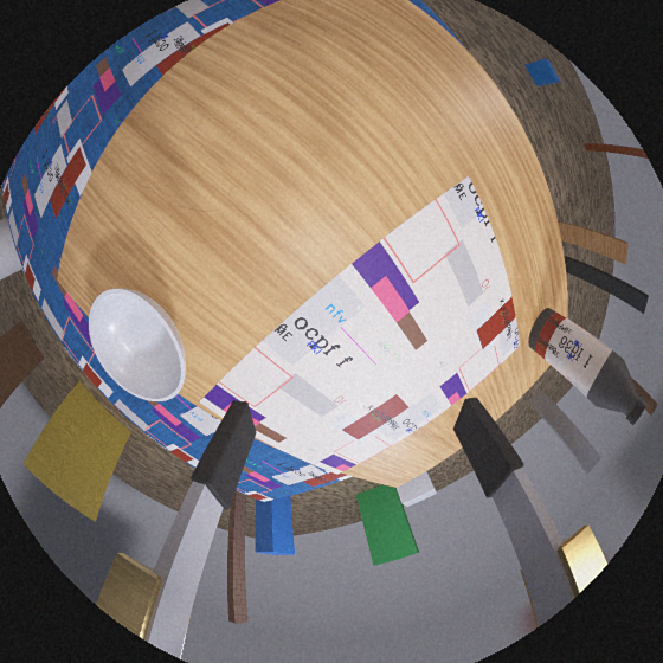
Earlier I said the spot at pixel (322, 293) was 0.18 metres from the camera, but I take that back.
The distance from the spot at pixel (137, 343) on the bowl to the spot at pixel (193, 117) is 0.17 metres.
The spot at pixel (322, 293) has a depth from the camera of 0.15 metres.
